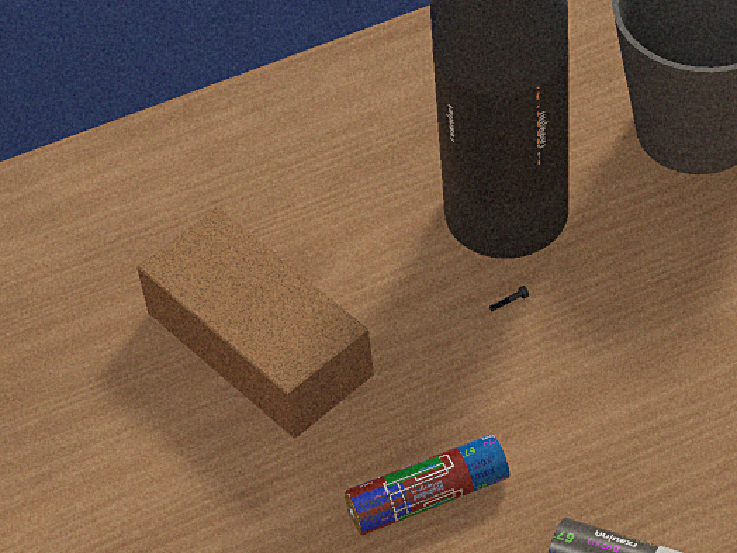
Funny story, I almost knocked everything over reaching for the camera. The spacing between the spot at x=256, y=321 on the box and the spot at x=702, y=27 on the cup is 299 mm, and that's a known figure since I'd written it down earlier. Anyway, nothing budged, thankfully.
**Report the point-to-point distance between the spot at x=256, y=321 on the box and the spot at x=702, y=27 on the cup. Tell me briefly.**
I get 299 mm.

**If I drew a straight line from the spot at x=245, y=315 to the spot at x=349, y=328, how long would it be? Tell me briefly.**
I get 52 mm.

